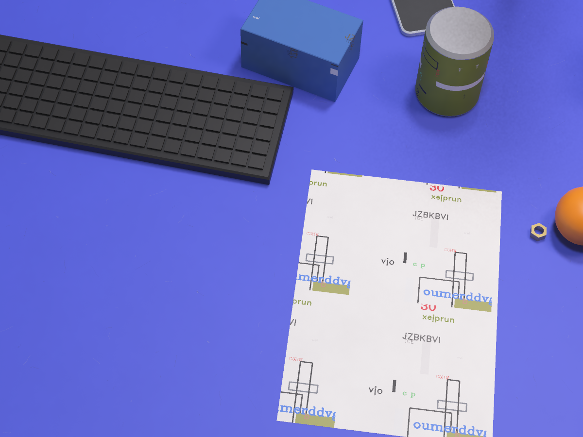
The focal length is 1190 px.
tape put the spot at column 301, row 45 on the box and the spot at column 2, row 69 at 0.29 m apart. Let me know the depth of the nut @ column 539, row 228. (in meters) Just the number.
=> 1.08
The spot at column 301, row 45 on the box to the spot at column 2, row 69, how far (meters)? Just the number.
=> 0.29
